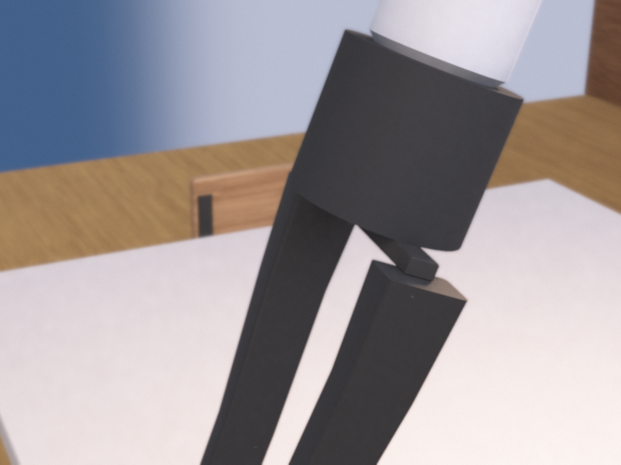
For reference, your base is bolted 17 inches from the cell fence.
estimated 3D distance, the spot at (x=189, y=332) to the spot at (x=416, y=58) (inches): 38.2
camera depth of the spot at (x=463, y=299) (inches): 12.7
